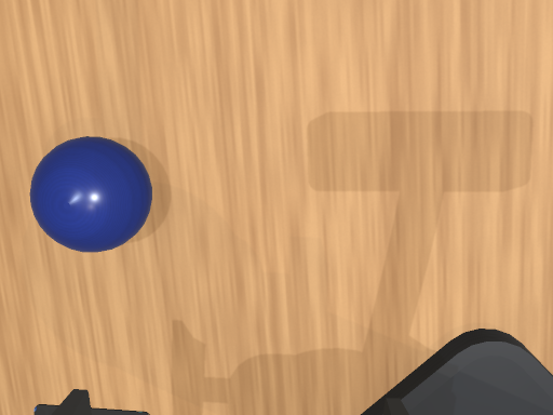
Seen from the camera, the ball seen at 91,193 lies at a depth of 18.1cm.
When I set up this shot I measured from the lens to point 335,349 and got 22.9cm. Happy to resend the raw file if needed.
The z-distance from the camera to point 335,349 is 22.9cm.
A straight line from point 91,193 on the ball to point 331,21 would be 10.7cm long.
